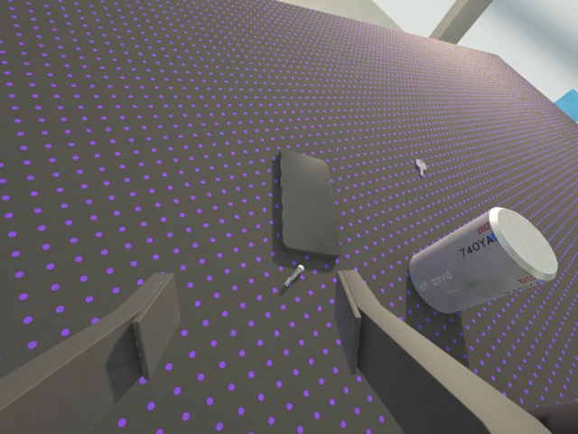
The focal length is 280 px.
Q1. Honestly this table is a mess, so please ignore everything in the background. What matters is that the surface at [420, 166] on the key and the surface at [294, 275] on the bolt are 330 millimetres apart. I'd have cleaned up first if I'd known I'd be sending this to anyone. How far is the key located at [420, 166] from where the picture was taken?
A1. 470 millimetres

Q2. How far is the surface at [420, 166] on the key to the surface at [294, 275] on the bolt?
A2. 330 millimetres

